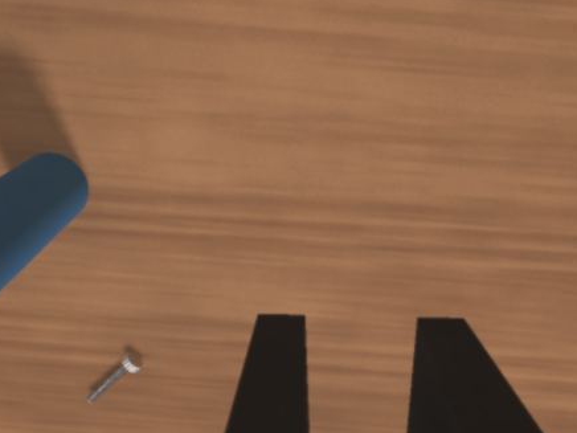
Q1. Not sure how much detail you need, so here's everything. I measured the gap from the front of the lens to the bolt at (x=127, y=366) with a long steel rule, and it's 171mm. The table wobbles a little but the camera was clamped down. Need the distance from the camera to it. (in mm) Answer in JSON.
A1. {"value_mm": 171}

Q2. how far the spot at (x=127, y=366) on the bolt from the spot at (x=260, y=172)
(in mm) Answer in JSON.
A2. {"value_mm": 61}

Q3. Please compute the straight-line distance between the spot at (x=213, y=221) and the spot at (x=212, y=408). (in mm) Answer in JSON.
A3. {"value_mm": 54}

